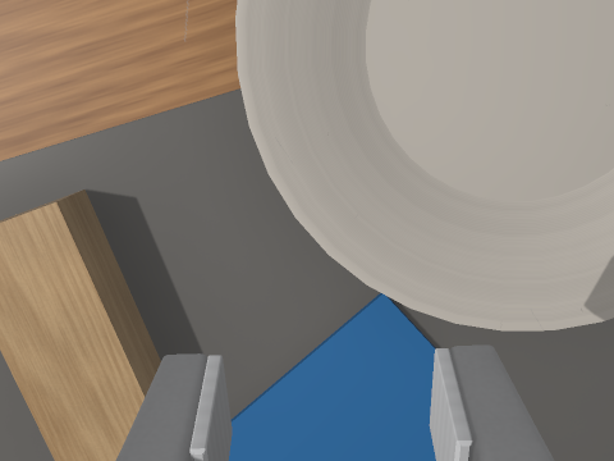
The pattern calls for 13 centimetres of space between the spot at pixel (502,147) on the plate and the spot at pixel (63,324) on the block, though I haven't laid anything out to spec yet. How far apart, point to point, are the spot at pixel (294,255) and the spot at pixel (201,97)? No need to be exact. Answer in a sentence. The spot at pixel (294,255) and the spot at pixel (201,97) are 6 centimetres apart.
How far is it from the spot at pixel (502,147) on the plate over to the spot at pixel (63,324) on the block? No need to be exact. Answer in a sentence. In the real scene, the spot at pixel (502,147) on the plate and the spot at pixel (63,324) on the block are separated by 15 centimetres, point to point.
